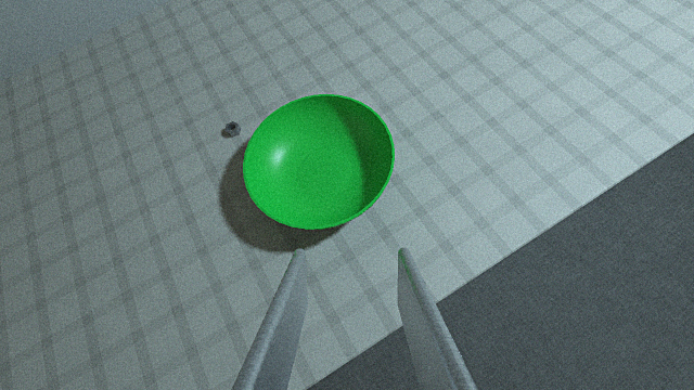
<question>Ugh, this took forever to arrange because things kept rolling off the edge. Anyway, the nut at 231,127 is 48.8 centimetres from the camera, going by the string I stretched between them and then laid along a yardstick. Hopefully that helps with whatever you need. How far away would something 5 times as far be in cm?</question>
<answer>That would be 244 centimetres.</answer>
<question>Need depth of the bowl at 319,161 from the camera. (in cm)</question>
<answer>The camera is 44.6 centimetres from the bowl at 319,161.</answer>
